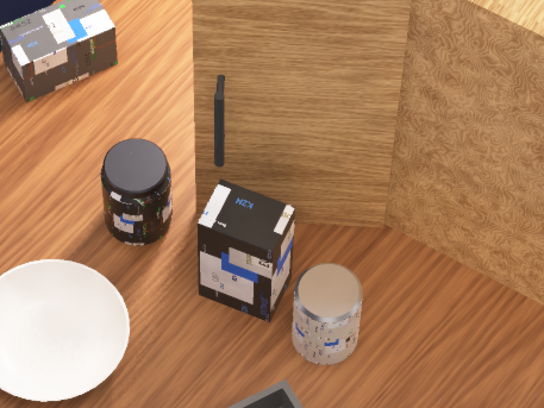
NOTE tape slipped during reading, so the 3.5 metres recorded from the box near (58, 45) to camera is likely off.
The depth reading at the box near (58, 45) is 2.63 metres.
